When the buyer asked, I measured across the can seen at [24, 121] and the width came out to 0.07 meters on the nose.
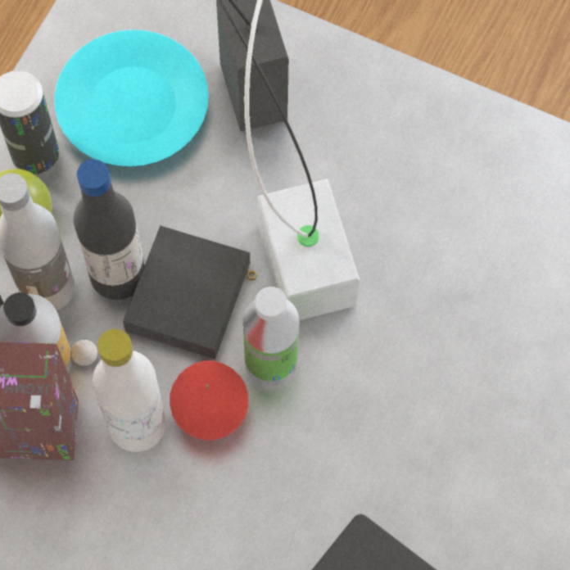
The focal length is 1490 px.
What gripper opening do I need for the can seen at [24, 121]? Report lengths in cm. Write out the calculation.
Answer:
Real size ≈ 7.0 cm, as given
There's nothing to calculate: the width is 7.0 cm.
